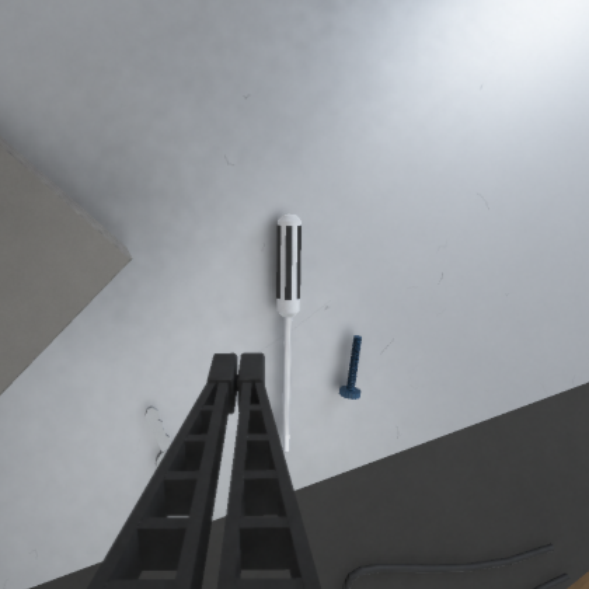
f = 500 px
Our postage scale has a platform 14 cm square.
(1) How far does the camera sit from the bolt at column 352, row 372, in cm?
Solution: 28.3 cm
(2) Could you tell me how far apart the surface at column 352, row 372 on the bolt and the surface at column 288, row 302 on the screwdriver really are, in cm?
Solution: 6 cm
